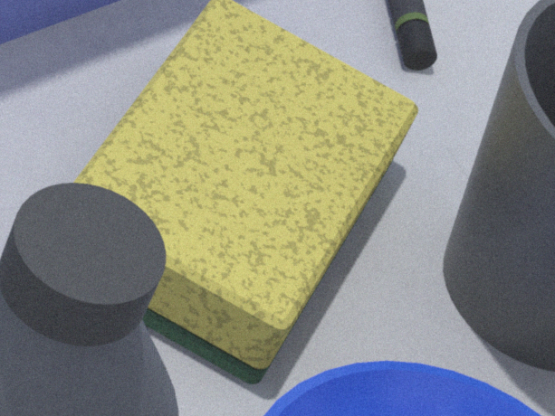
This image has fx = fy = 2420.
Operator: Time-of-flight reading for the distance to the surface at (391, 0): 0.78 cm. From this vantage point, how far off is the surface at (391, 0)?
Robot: Roughly 0.783 metres. The 0.78 cm figure must have the wrong number or unit.
